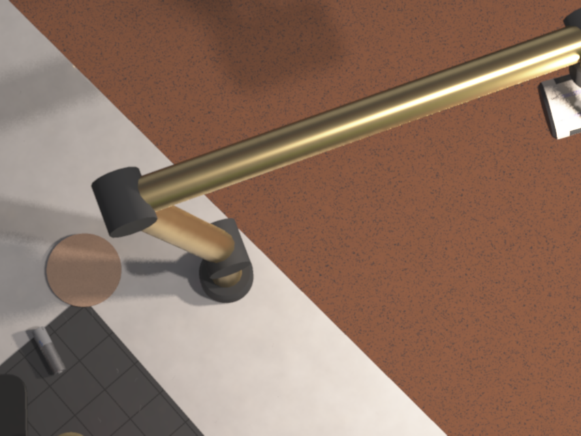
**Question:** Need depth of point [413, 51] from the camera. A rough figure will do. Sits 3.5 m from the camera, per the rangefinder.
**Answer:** 3.5 m.

